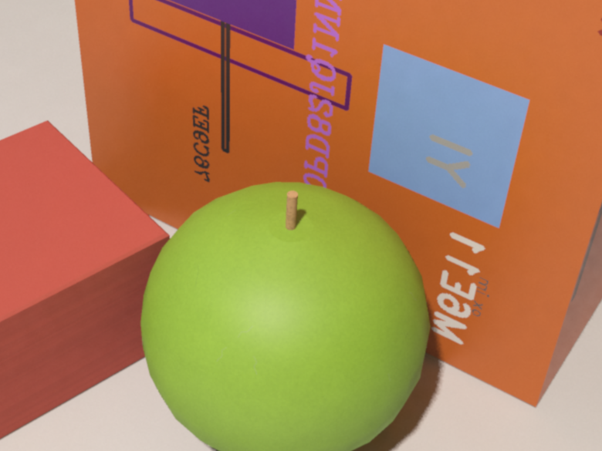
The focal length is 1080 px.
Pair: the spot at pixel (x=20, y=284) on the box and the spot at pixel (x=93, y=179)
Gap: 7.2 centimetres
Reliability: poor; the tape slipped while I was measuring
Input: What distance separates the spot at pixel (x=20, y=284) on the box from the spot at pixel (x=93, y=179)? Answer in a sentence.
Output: I'd say 4.3 centimetres.
